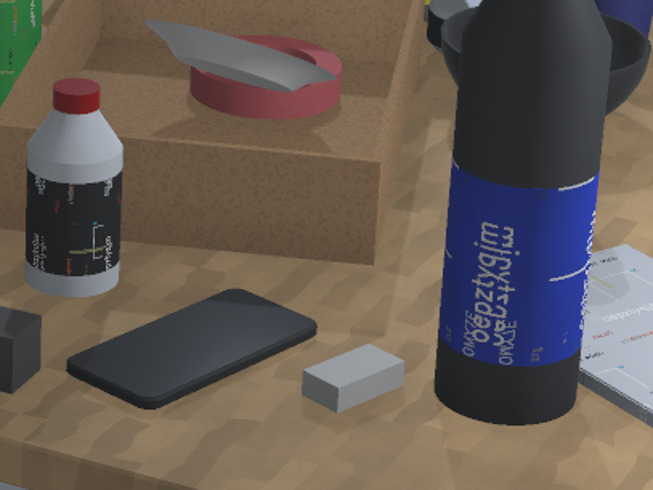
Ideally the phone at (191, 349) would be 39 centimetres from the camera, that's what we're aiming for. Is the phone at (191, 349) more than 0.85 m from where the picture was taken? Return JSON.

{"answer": true}

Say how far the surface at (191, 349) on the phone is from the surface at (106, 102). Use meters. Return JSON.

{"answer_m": 0.42}

